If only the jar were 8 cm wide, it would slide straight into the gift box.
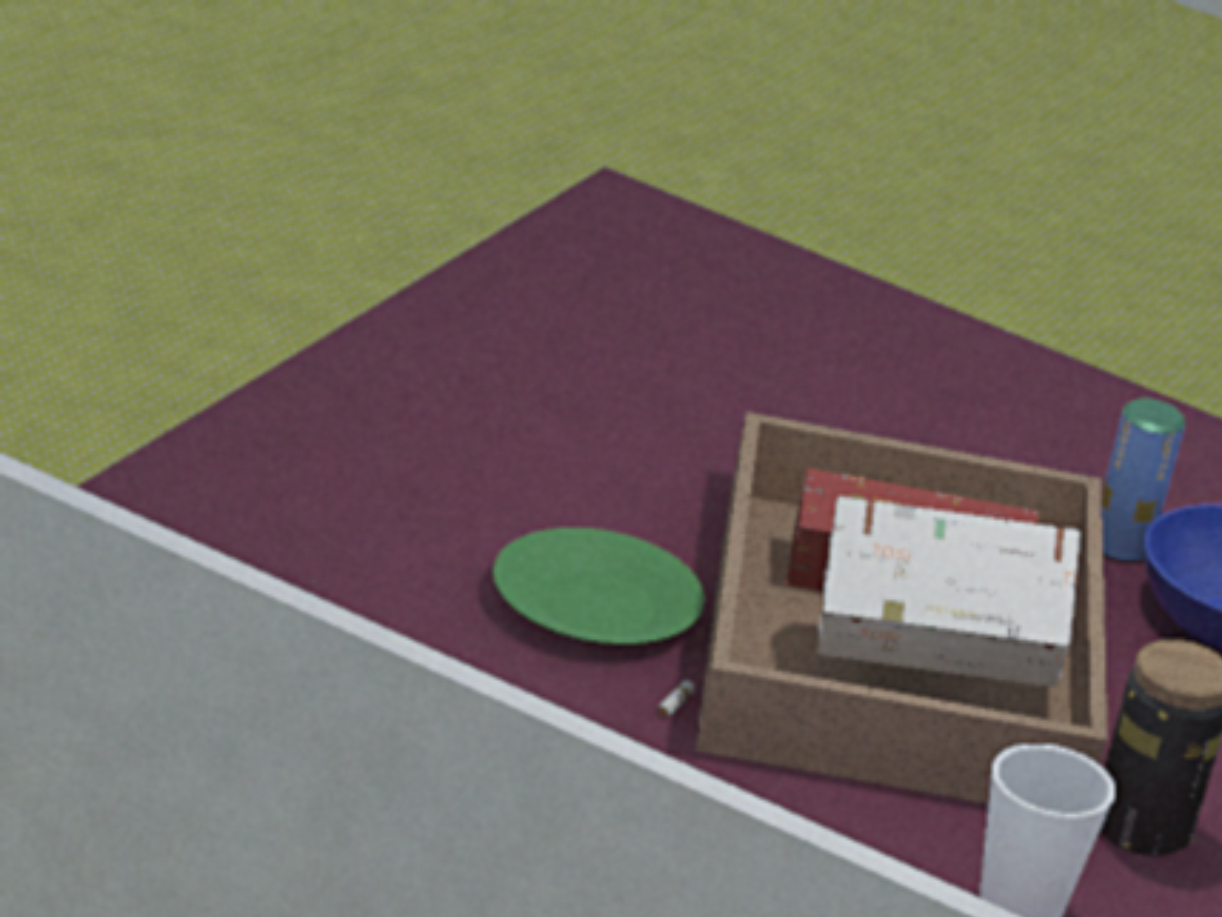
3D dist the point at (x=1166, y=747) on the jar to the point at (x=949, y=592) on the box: 22 cm
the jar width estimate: 7 cm
